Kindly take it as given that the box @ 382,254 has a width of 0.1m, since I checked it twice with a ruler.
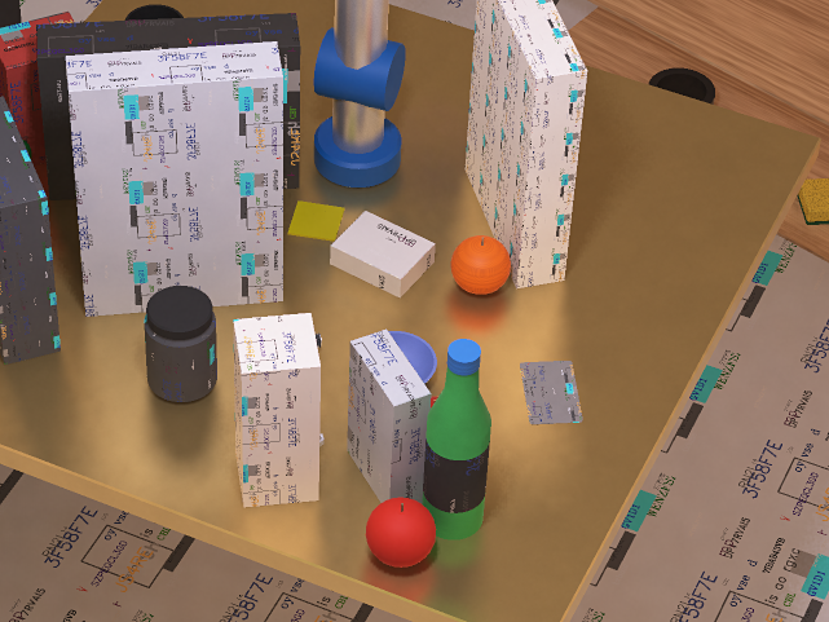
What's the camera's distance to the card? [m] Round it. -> It's 2.8m away.
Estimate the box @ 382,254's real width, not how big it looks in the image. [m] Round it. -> 0.1m wide.
